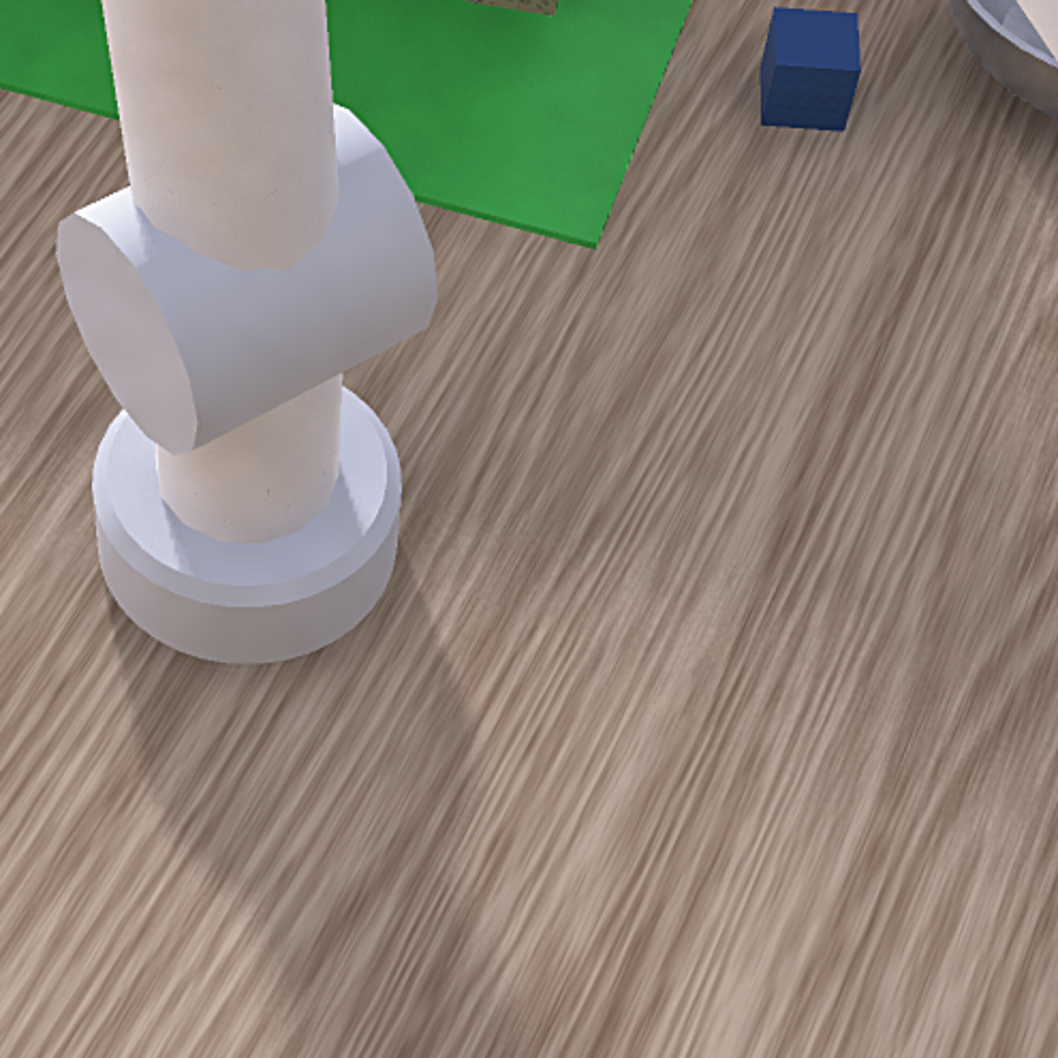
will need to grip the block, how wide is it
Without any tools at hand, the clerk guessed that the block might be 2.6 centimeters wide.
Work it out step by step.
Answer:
Distance ≈ 74.0 cm
Opposite edges: (761, 65), (859, 73)
Span in the image = √((859 - 761)² + (73 - 65)²) = 98 px
Focal length ≈ 2410 px
True span = distance · span in the image / focal length = 74.0 · 98 / 2410 = 3.0 cm
